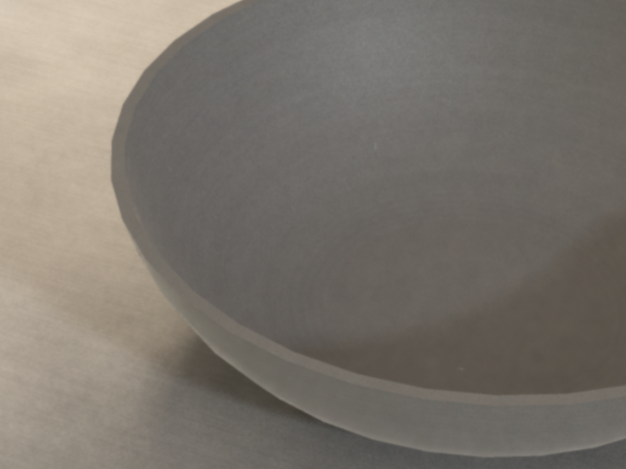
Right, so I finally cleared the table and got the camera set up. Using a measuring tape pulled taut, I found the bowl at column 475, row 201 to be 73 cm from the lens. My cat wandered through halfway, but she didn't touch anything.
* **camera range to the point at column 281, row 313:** 68.4 cm
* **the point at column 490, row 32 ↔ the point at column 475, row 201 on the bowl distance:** 5.6 cm
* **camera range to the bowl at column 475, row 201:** 73 cm
